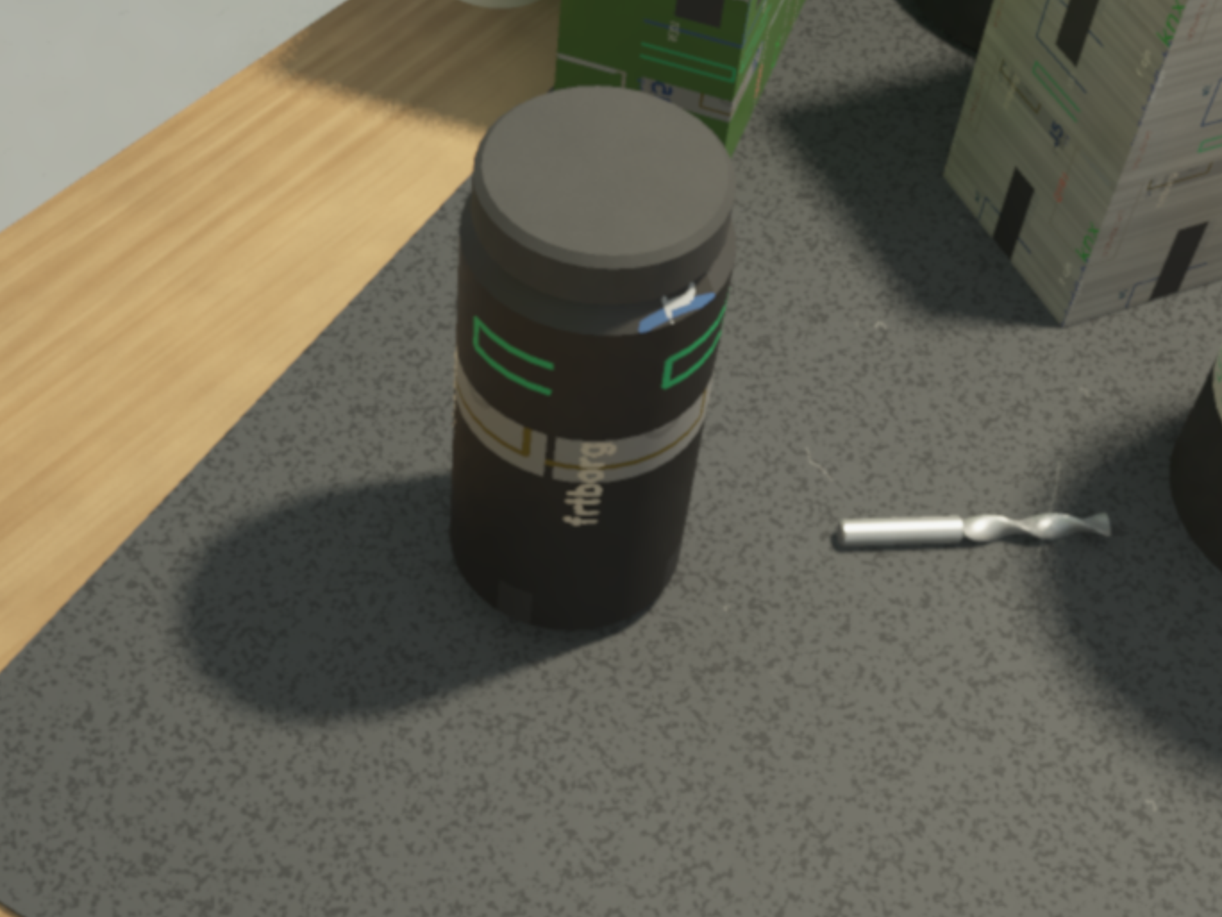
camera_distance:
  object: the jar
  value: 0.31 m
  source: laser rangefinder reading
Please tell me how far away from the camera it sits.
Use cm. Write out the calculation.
Distance = 31.0 cm (your figure)
Answer: 31.0 cm
